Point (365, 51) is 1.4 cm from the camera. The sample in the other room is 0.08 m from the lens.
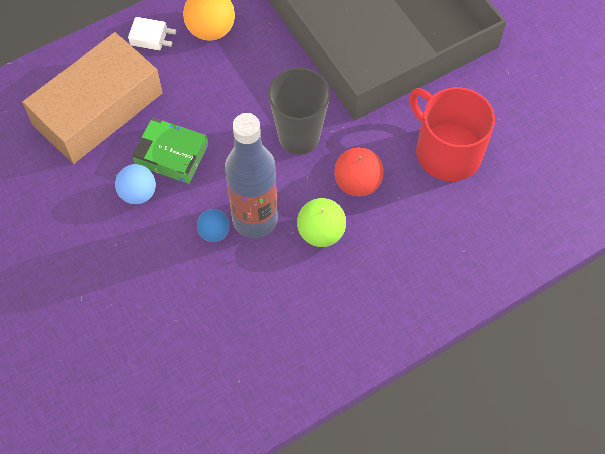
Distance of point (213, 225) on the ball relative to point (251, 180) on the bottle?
Roughly 0.12 m.
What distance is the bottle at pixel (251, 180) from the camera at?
Roughly 1.13 m.
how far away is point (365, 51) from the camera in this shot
Roughly 1.39 m. The 1.4 cm figure must have the wrong number or unit.
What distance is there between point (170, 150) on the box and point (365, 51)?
Roughly 0.32 m.
